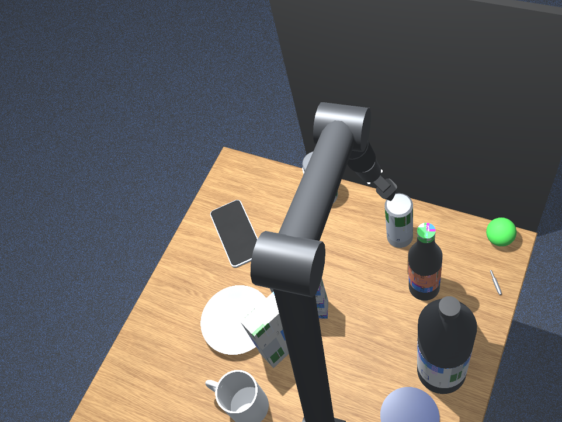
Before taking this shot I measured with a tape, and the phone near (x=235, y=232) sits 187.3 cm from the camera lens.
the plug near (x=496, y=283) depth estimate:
166.3 cm.
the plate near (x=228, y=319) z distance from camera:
174.7 cm.
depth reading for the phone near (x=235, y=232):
187.3 cm.
